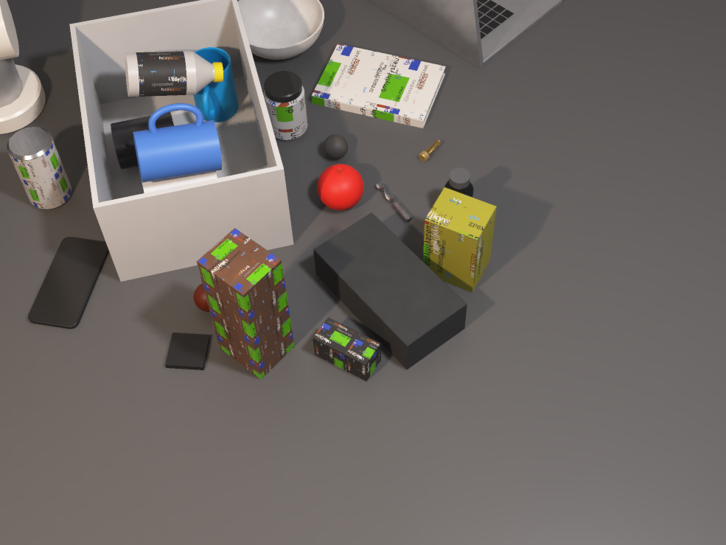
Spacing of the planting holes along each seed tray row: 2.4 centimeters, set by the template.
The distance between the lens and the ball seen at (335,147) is 162 centimeters.
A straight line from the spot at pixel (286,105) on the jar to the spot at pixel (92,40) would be 32 centimeters long.
